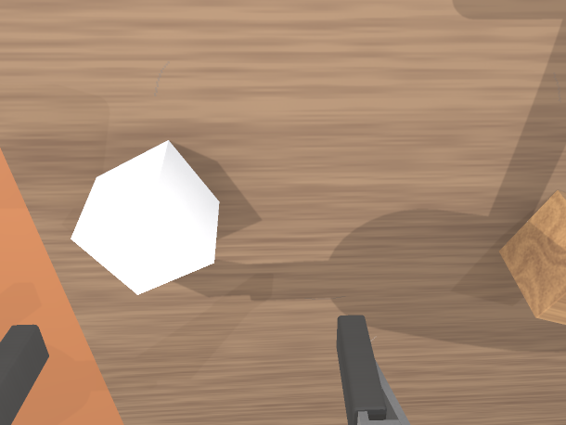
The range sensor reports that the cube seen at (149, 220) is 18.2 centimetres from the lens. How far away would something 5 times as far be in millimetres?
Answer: 910 mm
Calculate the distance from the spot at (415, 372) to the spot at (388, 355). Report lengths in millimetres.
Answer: 34 mm
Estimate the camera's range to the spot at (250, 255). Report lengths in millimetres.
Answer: 256 mm
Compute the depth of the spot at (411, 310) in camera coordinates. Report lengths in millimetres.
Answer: 296 mm
